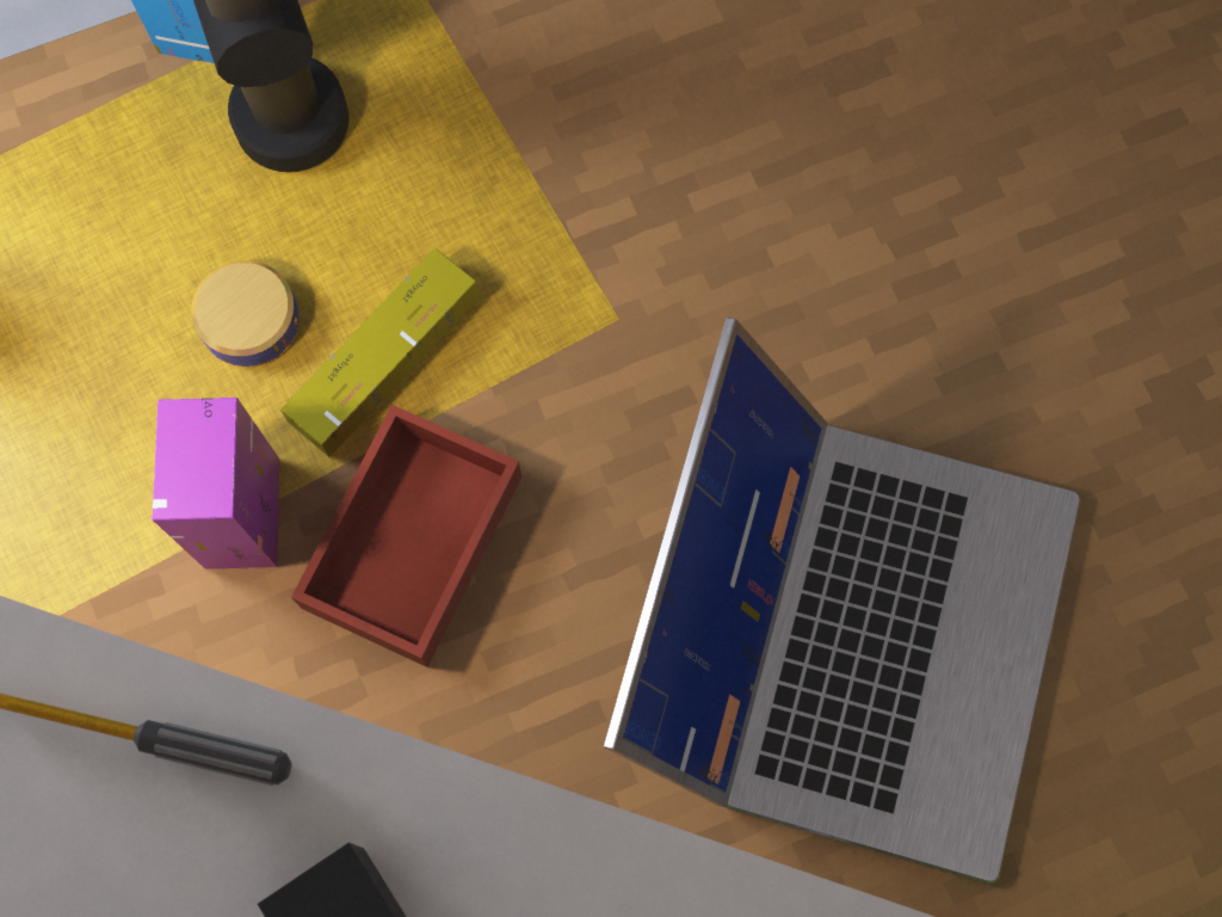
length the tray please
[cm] 17.8 centimeters
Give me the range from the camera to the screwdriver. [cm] 67.8 centimeters
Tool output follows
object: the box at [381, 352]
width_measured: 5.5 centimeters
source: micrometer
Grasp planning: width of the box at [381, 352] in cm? 5.5 centimeters
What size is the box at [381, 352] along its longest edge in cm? 19.1 centimeters
